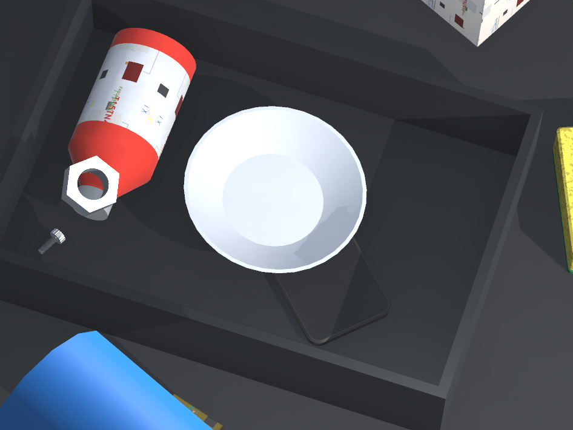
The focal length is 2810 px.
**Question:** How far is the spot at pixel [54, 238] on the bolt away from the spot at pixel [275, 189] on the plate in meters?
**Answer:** 0.18 m.

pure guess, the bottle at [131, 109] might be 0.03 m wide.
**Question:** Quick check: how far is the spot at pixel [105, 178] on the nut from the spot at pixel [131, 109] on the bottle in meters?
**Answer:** 0.06 m.

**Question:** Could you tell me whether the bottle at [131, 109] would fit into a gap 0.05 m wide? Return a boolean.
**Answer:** False

